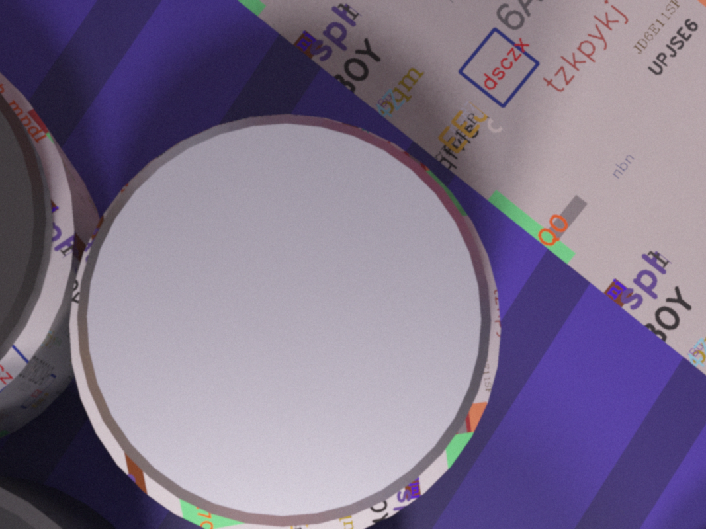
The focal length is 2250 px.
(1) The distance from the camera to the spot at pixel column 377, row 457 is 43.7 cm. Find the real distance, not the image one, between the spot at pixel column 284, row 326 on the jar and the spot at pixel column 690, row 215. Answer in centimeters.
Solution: 16.2
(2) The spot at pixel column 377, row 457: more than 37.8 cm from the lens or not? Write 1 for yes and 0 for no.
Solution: 1
